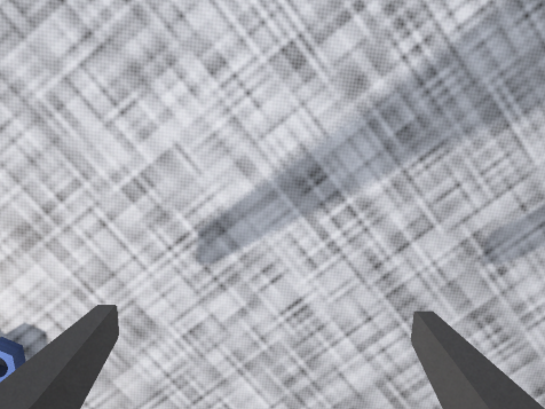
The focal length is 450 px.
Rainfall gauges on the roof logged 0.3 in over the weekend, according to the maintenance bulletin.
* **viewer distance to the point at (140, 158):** 6.8 in
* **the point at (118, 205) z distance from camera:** 7 in
